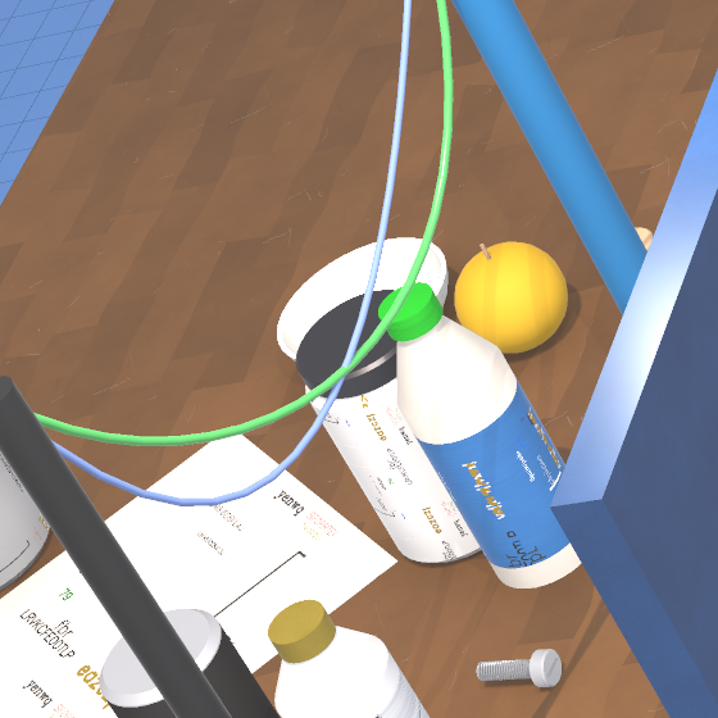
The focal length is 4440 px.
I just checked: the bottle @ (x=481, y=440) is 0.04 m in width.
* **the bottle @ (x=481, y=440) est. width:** 0.04 m
